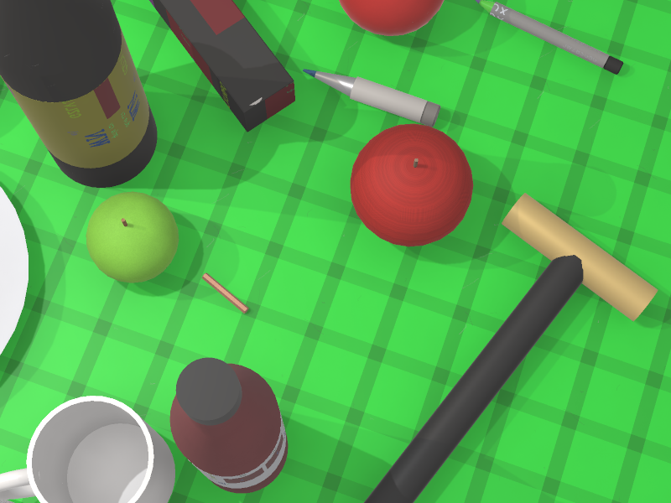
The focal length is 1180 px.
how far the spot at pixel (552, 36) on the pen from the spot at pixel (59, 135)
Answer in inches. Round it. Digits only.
14

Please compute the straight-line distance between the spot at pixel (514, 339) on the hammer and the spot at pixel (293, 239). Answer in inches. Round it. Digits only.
7

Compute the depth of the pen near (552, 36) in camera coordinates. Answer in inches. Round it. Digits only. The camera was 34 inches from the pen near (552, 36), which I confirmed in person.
34

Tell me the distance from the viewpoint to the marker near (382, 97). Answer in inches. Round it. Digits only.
33

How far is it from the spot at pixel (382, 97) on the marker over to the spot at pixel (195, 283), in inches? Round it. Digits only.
7

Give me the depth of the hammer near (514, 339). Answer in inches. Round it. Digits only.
31

